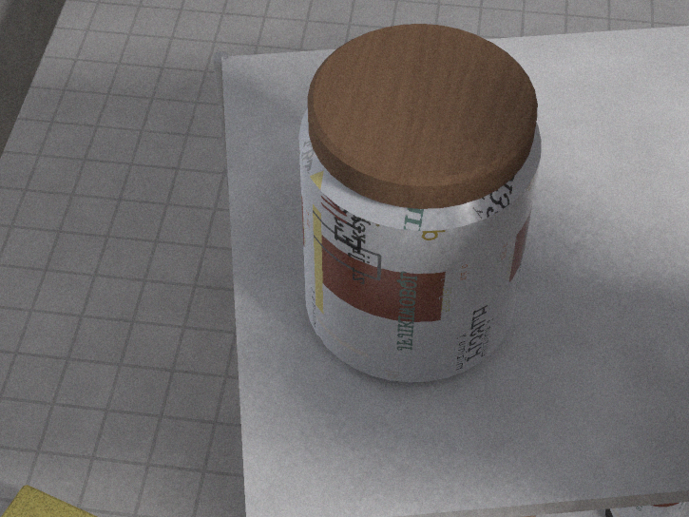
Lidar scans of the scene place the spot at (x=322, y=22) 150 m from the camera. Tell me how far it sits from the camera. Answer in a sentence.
About 1.117 m, going by the photo. Is 150 m a typo?
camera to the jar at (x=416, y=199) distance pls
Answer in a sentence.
I'd estimate 0.411 m.
